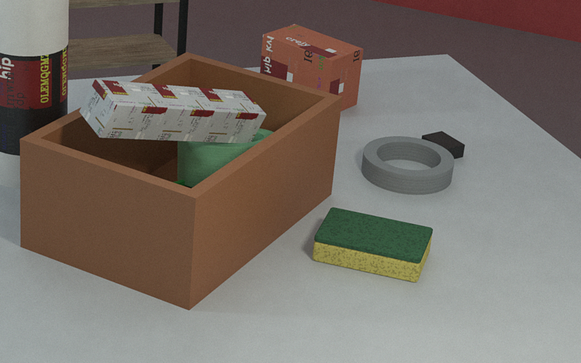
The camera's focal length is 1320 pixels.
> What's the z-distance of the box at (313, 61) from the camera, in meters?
Roughly 1.66 m
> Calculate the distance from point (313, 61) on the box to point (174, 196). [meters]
Roughly 0.51 m
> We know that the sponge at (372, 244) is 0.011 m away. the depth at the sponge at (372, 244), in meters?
About 1.33 m, going by the photo. Is 0.011 m a typo?
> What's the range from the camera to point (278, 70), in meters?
Roughly 1.71 m
